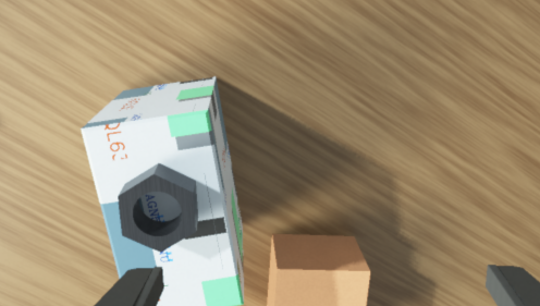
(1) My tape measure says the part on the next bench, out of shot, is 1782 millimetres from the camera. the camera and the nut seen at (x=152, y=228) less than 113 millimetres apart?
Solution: No
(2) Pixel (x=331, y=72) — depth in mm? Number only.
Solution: 215
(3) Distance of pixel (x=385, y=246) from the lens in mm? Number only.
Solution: 236
